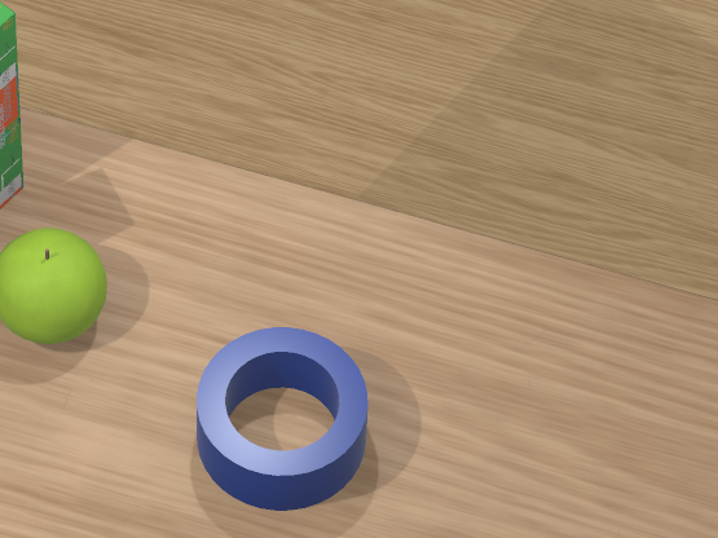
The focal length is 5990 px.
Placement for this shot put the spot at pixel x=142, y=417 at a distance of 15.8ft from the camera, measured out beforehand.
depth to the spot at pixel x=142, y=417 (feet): 15.8
